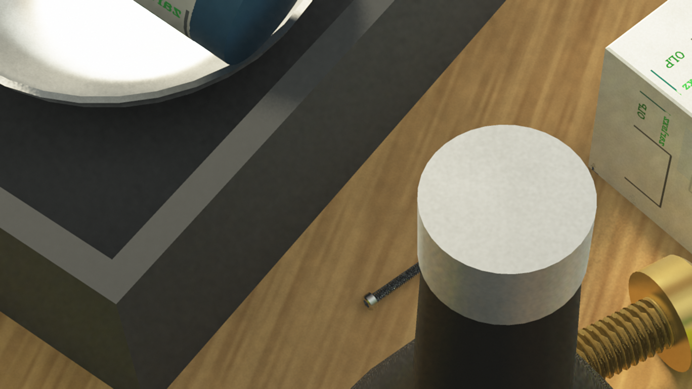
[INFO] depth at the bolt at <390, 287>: 63 cm.
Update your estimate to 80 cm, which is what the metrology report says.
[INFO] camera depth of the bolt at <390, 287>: 80 cm.
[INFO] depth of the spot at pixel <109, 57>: 88 cm.
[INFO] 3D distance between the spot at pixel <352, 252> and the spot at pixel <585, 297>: 11 cm.
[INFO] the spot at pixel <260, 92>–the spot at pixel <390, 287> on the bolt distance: 13 cm.
